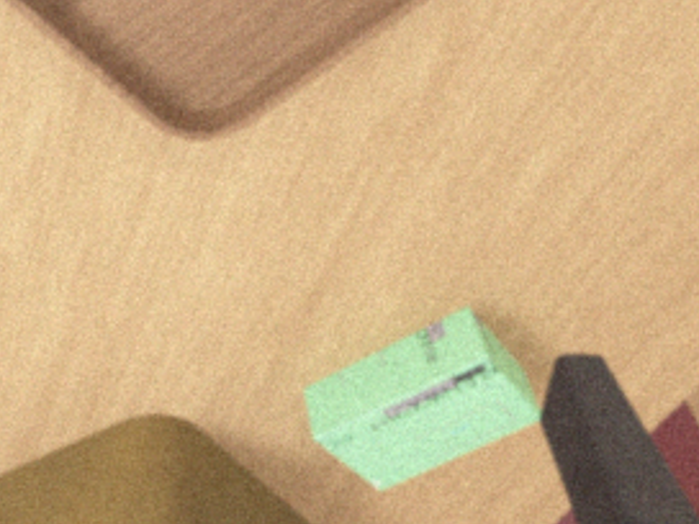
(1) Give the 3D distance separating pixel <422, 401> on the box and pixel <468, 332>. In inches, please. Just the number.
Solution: 1.5
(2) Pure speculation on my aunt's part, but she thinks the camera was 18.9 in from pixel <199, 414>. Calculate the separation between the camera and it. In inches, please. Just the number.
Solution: 18.2
